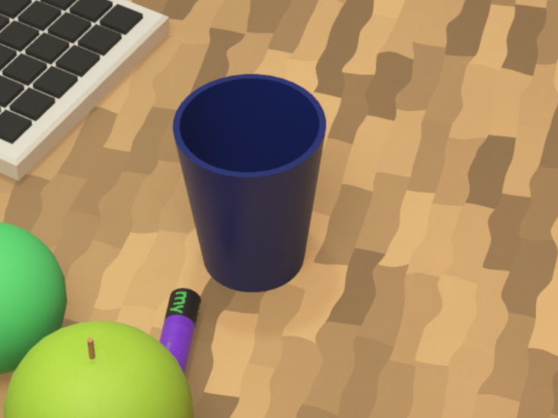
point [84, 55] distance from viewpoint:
104.8 centimetres
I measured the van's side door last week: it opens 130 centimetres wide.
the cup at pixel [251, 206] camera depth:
90.5 centimetres
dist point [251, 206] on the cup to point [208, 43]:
19.6 centimetres
